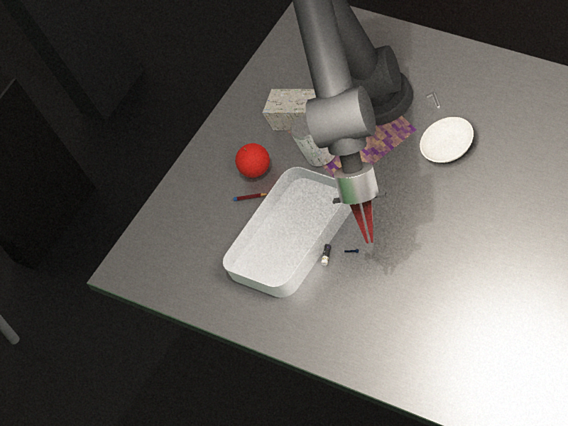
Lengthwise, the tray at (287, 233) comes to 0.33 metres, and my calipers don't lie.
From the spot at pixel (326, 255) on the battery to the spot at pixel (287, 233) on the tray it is 0.15 metres.
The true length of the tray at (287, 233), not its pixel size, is 0.33 metres.
